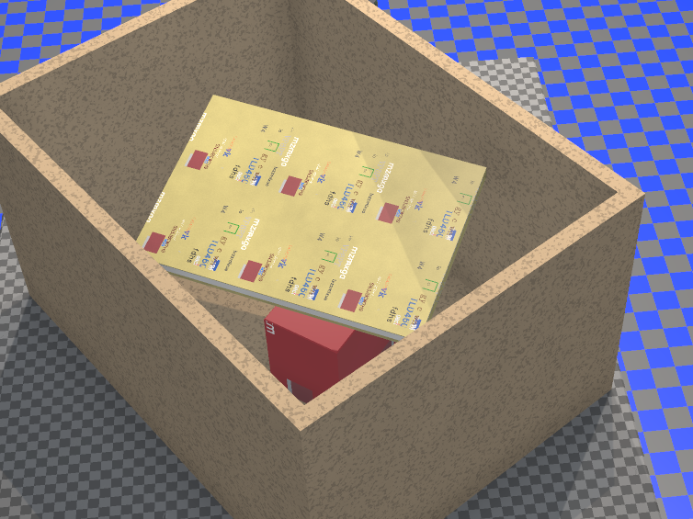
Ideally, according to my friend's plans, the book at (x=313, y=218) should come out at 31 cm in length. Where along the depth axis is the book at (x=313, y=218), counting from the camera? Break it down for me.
Real size ≈ 22.6 cm
Opposite edges: (171, 173), (454, 258)
Size in the image = √((454 - 171)² + (258 - 173)²) = 295 px
Focal length ≈ 1340 px
Distance = focal length × real size / size in the image = 1340 × 22.6 / 295 = 102.7 cm
